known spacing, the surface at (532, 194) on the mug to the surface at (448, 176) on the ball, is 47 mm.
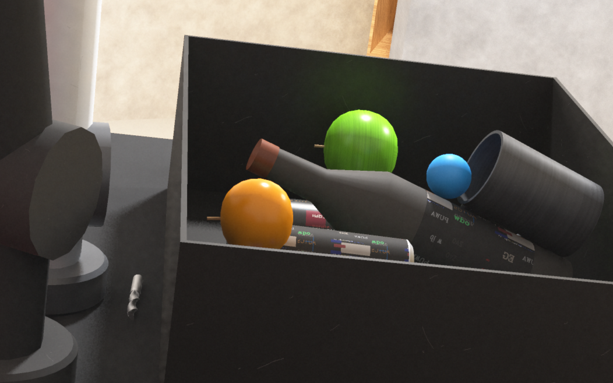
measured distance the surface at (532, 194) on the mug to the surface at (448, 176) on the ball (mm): 47
